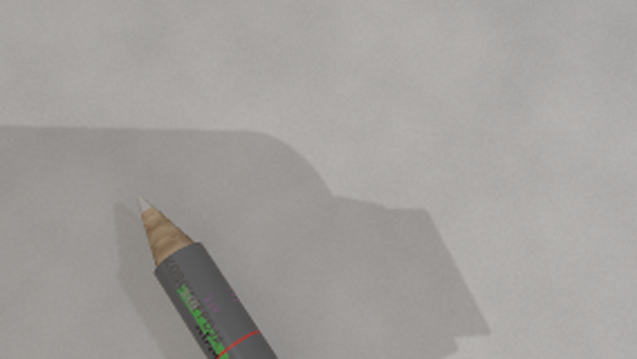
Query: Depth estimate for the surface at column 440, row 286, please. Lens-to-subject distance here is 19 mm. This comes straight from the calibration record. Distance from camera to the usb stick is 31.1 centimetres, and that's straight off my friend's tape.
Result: Roughly 19.3 centimetres. The 19 mm figure must have the wrong number or unit.
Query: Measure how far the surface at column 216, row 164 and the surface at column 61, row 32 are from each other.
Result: 6.2 centimetres
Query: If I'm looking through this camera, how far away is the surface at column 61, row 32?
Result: 22.9 centimetres
